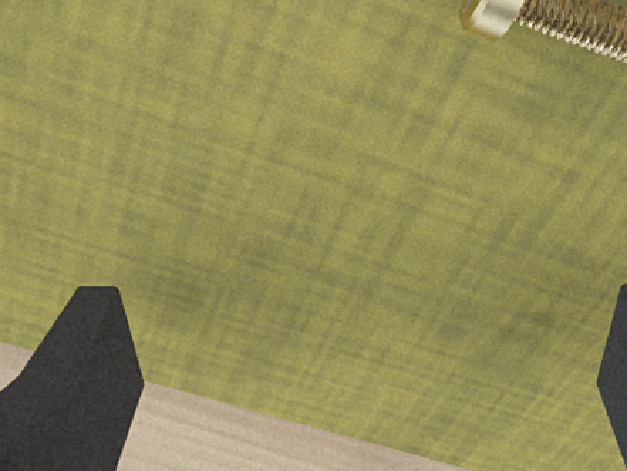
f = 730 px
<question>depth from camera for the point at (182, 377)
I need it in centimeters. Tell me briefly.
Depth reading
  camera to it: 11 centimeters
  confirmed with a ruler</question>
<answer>Depth: 11 cm.</answer>
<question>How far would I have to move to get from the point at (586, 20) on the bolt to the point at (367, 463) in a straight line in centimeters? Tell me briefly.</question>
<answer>Straight line: 8.2 cm.</answer>
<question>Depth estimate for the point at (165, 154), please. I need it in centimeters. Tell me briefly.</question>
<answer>It's 8.6 cm away.</answer>
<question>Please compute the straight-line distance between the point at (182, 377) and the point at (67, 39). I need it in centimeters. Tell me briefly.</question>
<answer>I get 5.3 cm.</answer>
